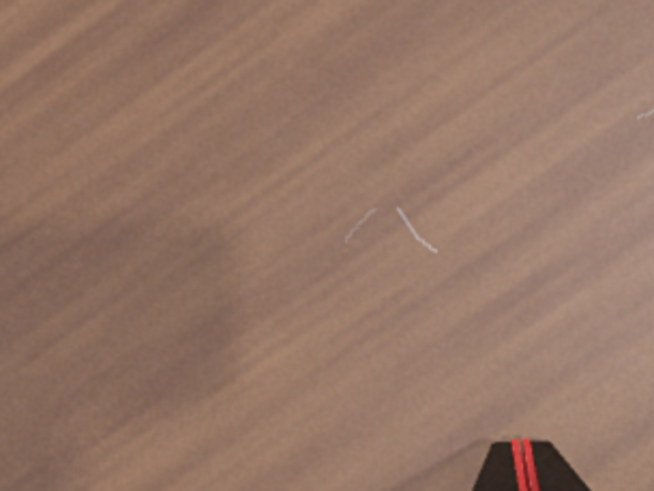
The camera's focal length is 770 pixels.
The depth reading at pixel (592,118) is 136 millimetres.
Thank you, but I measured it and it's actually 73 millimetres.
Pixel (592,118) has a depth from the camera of 73 millimetres.
